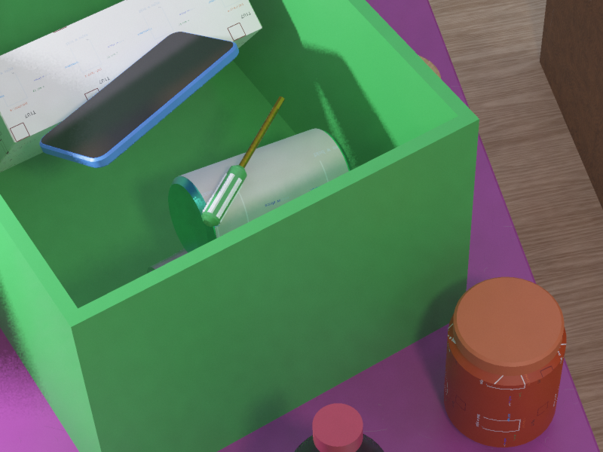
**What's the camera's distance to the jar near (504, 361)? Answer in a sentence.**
The depth of the jar near (504, 361) is 1102 mm.

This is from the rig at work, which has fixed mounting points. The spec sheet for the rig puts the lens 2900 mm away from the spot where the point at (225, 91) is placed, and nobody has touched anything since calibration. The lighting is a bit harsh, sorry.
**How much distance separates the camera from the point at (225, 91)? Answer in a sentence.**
The point at (225, 91) is at a depth of 2900 mm.

